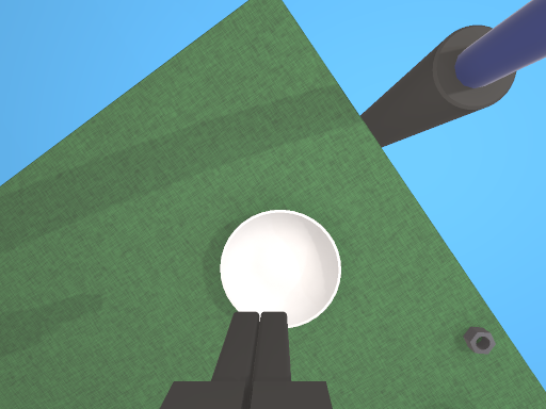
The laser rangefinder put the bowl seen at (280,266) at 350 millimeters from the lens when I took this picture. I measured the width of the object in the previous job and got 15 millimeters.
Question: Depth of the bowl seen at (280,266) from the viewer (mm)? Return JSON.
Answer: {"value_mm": 350}

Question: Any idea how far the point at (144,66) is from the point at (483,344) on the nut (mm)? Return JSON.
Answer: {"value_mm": 1162}

